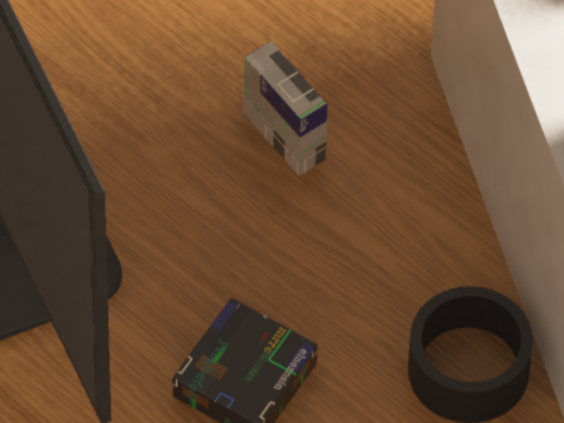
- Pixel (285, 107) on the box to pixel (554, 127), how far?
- Around 0.3 m
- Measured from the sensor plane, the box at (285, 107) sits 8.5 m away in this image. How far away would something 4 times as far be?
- 34 m
